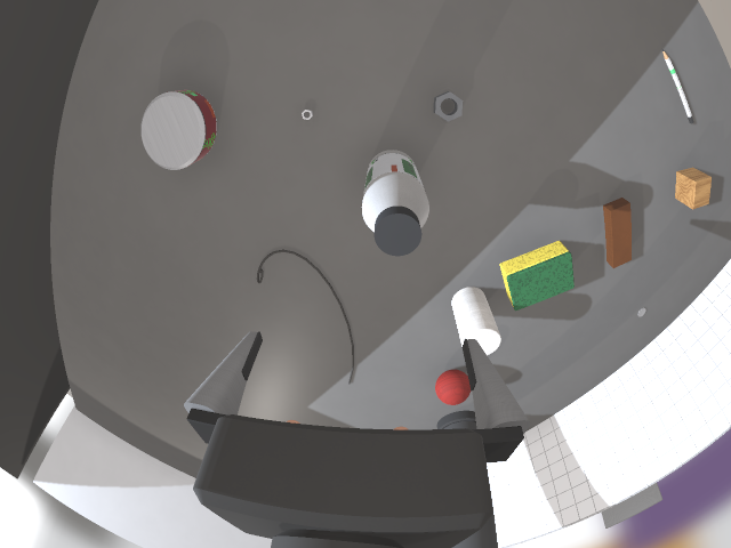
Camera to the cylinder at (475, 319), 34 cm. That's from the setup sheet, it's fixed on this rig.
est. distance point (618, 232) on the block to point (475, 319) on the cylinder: 21.7 cm
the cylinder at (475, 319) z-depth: 34 cm
